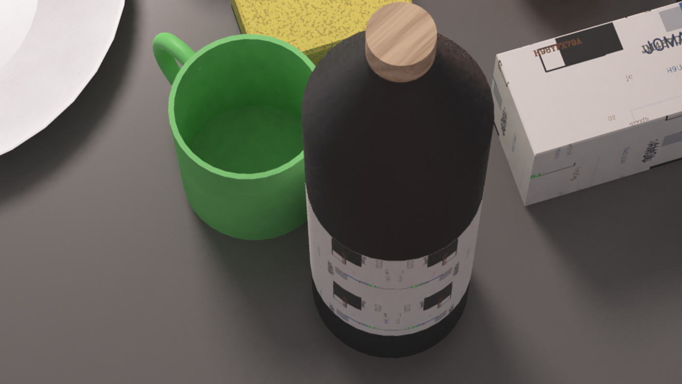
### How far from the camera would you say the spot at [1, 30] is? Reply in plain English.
119.3 cm from the camera.

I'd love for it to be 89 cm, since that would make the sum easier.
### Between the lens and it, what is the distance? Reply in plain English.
119.3 cm.

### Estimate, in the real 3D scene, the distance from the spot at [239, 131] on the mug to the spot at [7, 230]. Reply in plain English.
Somewhere around 14.4 cm.

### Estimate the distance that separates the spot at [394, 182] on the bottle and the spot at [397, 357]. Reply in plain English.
That's roughly 24.1 cm.

